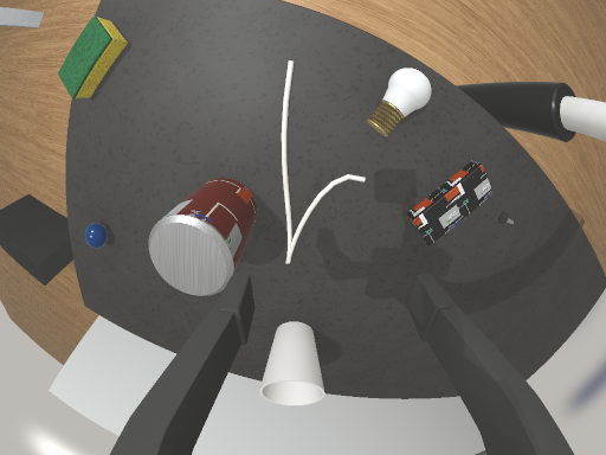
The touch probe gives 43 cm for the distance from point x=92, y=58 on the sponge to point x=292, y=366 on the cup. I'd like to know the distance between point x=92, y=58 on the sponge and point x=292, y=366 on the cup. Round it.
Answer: 43 cm
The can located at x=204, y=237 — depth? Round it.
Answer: About 16 cm
